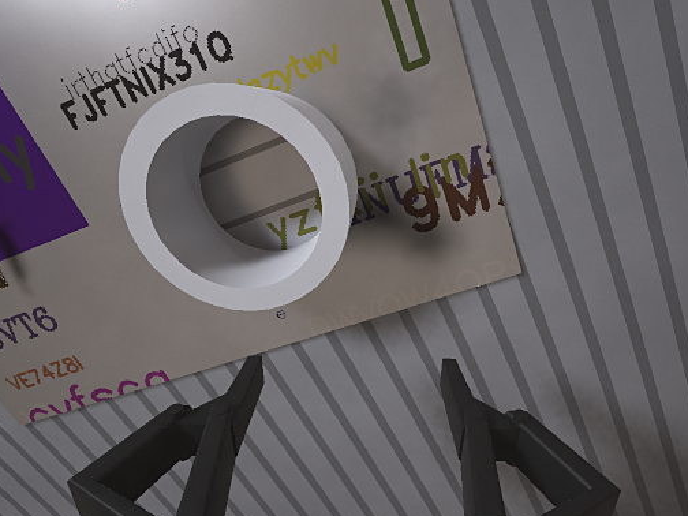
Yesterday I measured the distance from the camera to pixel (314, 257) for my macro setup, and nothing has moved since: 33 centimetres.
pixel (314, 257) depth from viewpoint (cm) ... 33
